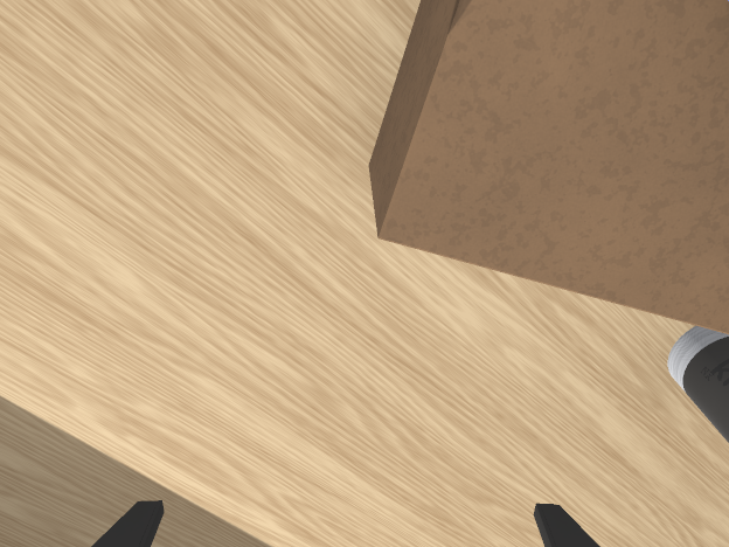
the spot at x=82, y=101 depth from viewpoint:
224 mm
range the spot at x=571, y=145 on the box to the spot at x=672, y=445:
250 mm
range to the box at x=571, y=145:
154 mm
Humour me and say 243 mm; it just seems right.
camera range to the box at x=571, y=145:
154 mm
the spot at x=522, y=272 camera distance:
172 mm
